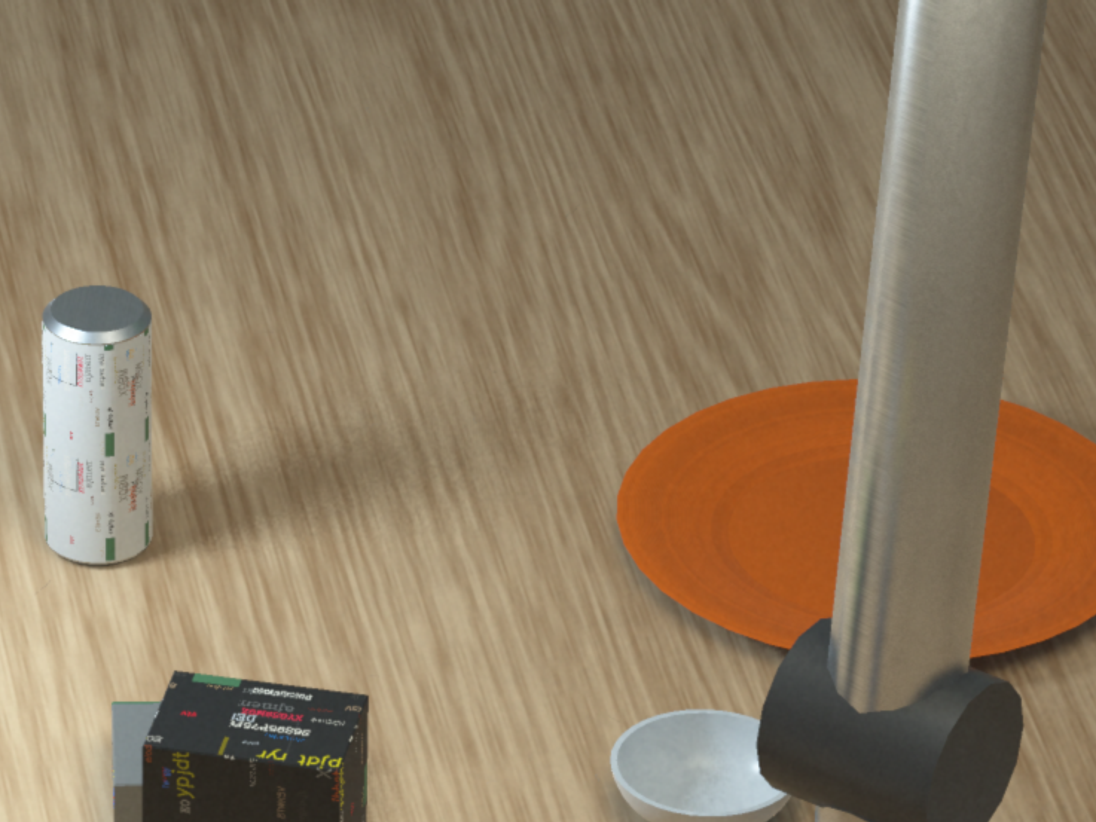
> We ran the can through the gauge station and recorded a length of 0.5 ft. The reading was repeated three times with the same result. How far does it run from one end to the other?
0.5 ft
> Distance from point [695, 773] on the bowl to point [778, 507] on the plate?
~0.9 ft
